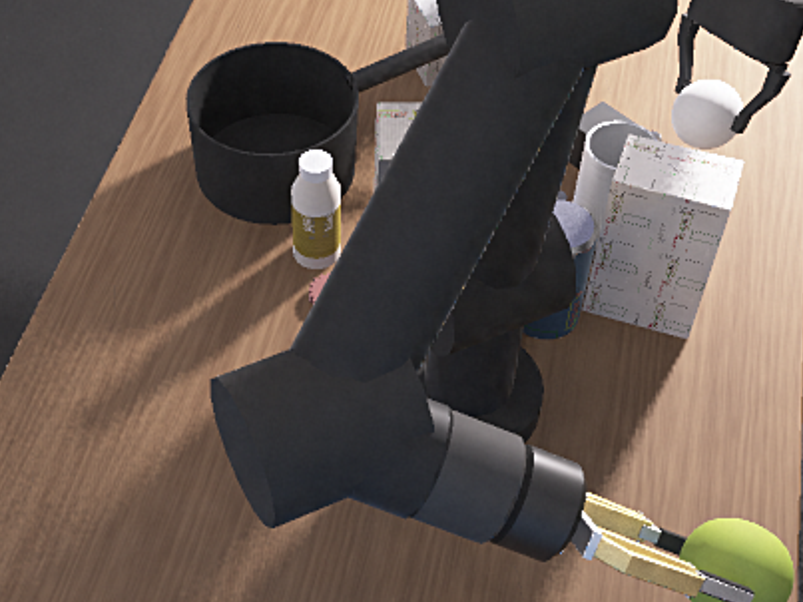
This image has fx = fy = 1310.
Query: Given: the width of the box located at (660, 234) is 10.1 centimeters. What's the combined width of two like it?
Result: 20.2 centimeters.
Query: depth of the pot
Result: 147 centimeters.
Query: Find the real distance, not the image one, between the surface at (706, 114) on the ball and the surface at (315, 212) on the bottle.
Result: 40.2 centimeters.
